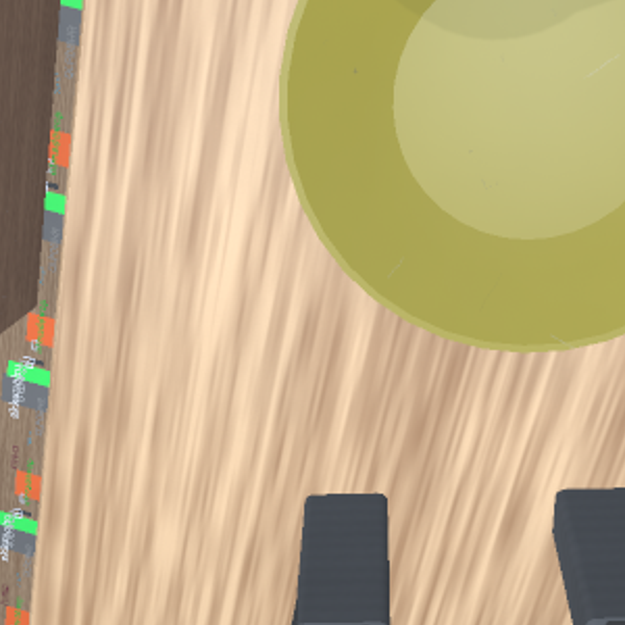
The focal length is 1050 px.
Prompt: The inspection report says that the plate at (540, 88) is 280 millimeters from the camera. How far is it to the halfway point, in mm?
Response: 140

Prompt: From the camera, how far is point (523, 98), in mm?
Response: 282

